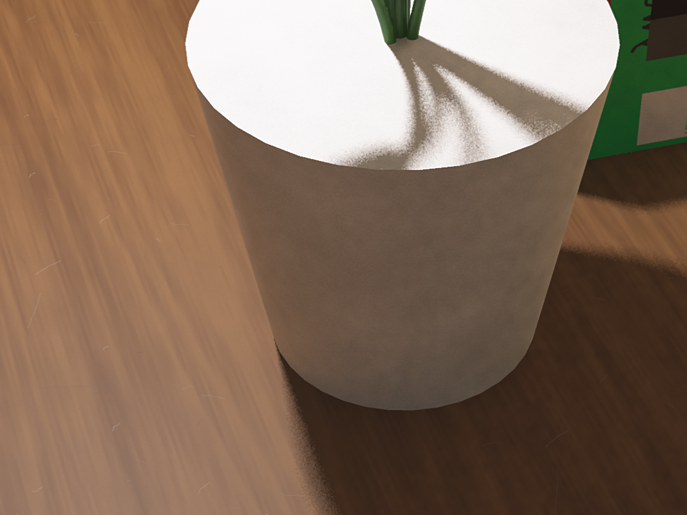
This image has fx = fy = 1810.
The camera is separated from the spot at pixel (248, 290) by 69.7 cm.
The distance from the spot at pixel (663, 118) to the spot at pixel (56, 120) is 25.7 cm.
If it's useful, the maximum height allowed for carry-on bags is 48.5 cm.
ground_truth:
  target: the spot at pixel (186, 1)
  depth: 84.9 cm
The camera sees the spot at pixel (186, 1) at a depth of 84.9 cm.
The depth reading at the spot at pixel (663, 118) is 74.9 cm.
